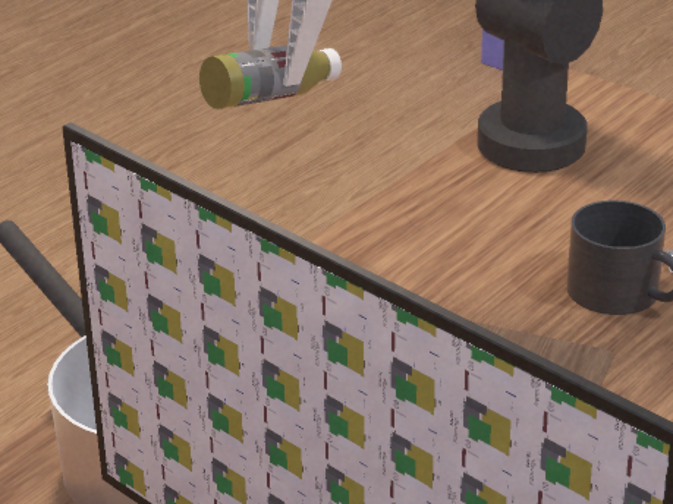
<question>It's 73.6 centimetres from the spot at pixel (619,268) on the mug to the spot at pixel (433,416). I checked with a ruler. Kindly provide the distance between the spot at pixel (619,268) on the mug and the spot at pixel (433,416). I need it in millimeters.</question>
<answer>736 mm</answer>
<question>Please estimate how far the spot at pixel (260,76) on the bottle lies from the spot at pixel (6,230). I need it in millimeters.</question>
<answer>about 306 mm</answer>
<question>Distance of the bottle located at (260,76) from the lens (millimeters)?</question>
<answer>about 1801 mm</answer>
